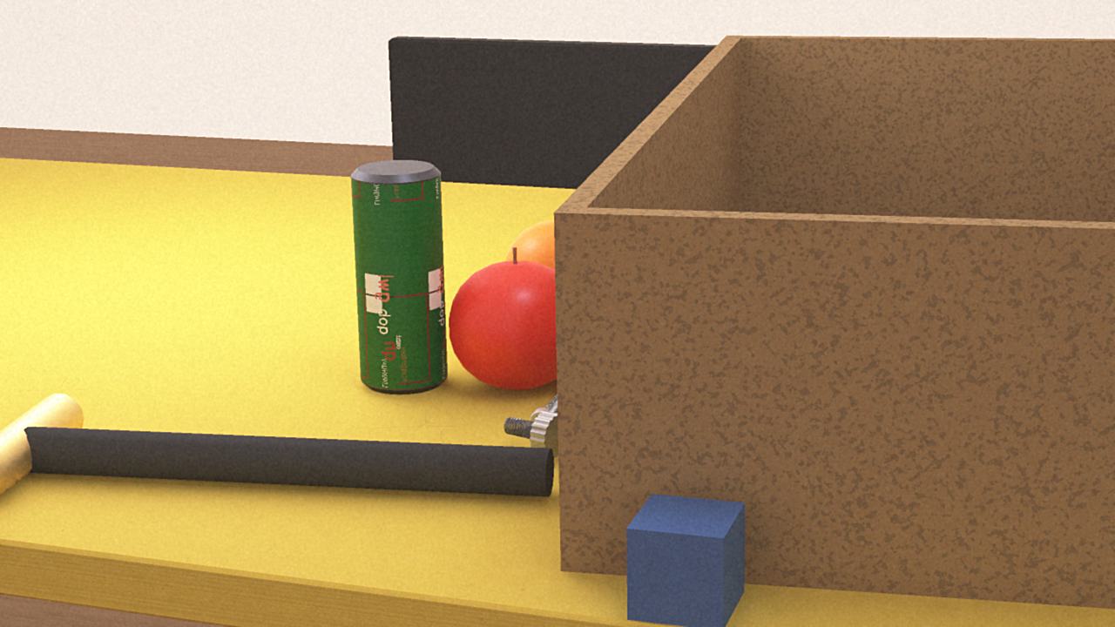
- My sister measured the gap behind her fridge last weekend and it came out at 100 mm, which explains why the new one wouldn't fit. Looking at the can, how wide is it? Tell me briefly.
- The width across the can works out to 52 mm.
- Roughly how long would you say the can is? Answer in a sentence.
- The true length of the can, not its pixel size, is 139 mm.
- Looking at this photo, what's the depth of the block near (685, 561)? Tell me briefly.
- The camera depth at the block near (685, 561) is 819 mm.
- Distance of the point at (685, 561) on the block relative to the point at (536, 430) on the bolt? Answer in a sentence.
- The Euclidean distance from the point at (536, 430) on the bolt to the point at (685, 561) on the block measures 224 mm.
